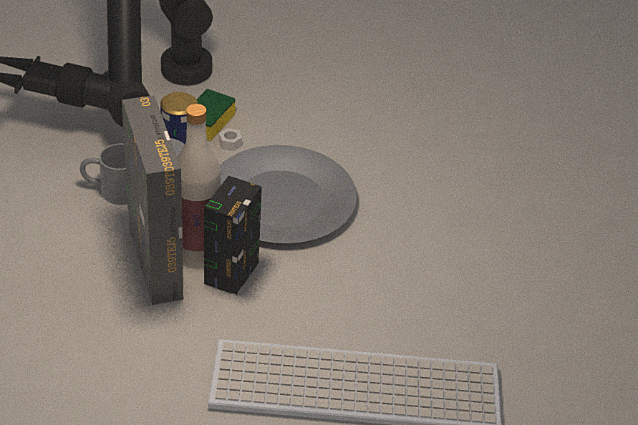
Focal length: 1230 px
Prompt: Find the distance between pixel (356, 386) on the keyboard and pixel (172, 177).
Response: Around 1.4 feet.

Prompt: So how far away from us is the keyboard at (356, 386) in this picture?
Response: Around 6 feet.

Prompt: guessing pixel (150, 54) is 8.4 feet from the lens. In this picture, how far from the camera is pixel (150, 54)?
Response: Around 8.1 feet.

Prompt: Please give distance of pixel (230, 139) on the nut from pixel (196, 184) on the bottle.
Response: Around 1.2 feet.

